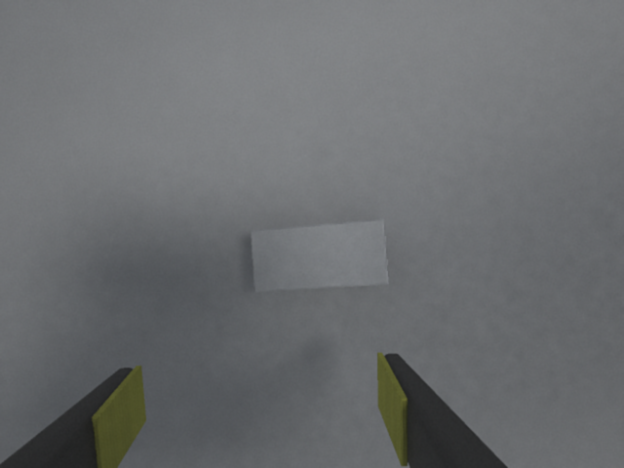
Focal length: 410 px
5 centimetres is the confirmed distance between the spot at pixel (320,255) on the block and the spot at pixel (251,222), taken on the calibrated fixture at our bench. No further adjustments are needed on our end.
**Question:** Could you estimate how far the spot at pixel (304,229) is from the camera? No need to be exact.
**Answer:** approx. 19 centimetres

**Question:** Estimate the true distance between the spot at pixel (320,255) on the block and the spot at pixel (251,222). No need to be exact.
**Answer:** 5 centimetres

